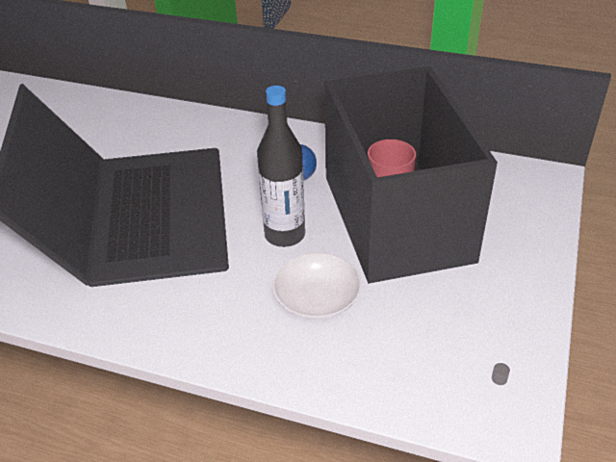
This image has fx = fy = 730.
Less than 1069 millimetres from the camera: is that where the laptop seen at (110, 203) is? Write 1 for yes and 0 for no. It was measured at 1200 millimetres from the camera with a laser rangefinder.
0

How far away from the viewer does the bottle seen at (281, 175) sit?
1033 millimetres.

